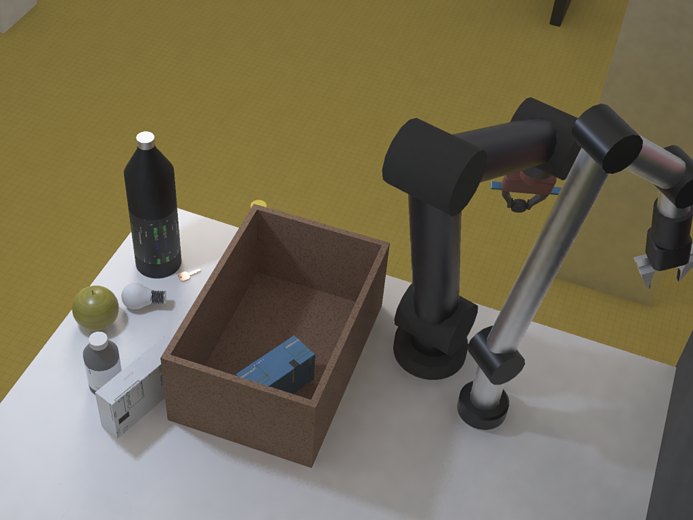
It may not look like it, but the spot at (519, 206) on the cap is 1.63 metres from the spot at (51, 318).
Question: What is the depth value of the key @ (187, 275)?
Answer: 1.97 metres

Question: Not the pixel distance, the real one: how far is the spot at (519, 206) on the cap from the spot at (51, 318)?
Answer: 1.63 metres

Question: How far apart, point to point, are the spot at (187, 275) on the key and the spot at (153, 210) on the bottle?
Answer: 0.18 metres

